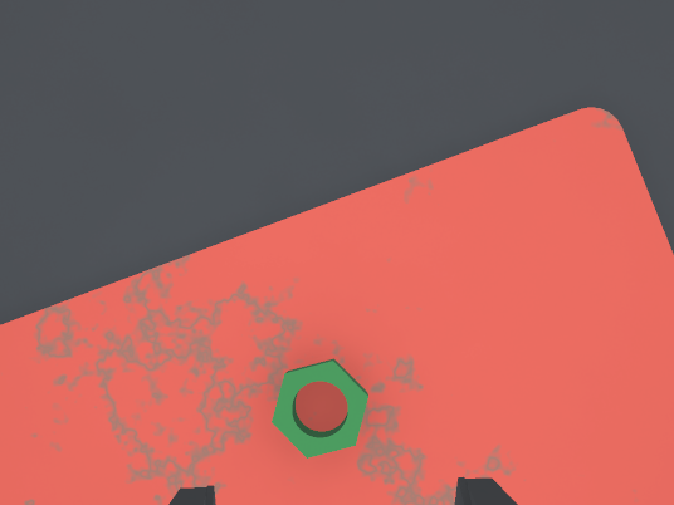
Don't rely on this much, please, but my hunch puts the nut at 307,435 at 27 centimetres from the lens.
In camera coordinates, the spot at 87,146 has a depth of 27 centimetres.
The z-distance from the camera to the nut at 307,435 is 25 centimetres.
